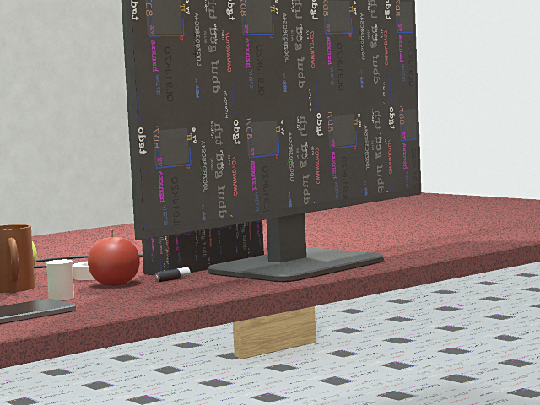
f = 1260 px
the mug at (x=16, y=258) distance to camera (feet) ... 5.5
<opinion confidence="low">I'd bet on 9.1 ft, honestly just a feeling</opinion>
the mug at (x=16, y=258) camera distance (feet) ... 5.5
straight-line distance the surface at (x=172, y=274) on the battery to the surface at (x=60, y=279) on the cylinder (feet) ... 0.6
